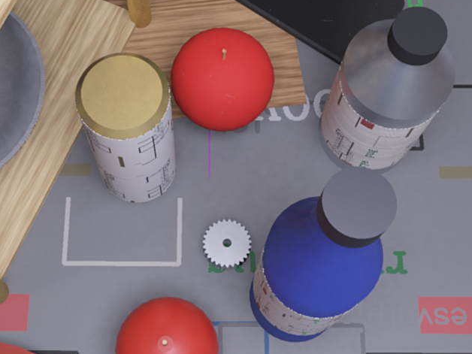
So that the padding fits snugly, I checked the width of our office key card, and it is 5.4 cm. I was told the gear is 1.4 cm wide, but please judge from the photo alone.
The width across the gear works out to 3.1 cm.
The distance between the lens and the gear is 53.3 cm.
